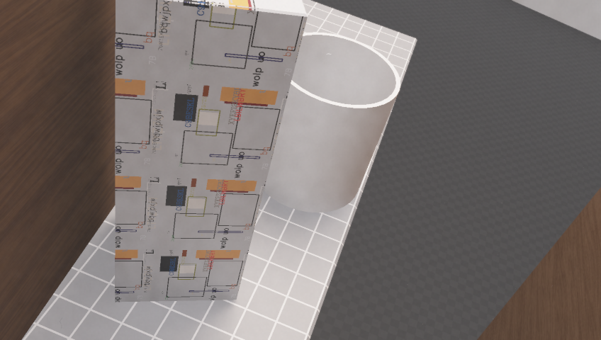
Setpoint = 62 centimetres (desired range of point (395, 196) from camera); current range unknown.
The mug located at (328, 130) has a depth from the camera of 36.5 centimetres.
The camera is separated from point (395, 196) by 159.8 centimetres.
